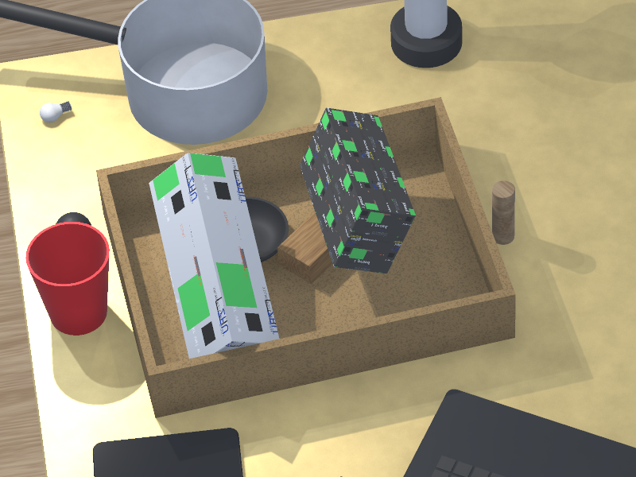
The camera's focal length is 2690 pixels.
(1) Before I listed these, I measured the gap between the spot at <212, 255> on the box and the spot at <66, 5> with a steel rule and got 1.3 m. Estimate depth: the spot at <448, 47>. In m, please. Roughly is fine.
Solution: 2.6 m
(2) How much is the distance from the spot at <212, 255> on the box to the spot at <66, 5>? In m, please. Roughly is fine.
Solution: 1.3 m
